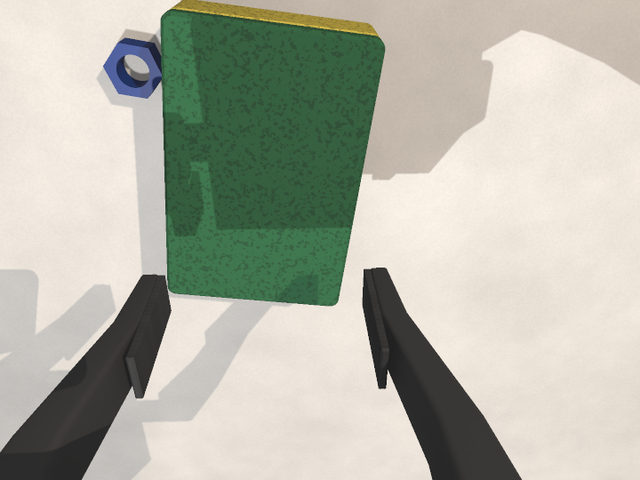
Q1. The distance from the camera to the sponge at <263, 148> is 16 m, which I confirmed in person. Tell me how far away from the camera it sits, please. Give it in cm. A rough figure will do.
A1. That 16 m doesn't fit this picture. I'd estimate 16 cm.

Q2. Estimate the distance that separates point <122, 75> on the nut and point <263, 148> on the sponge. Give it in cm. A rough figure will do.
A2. about 5 cm

